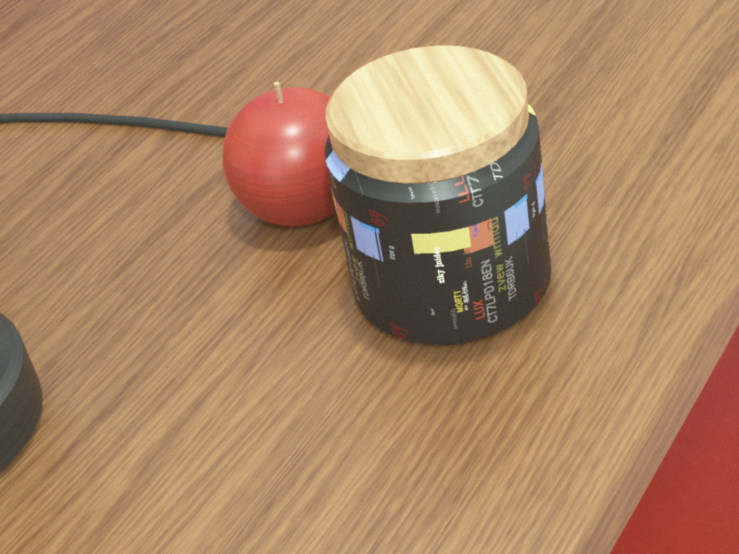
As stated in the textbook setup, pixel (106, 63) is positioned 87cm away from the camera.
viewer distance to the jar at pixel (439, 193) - 56.6cm
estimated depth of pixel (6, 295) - 70.2cm
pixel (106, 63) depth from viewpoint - 87cm
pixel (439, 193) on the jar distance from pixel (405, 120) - 3.6cm
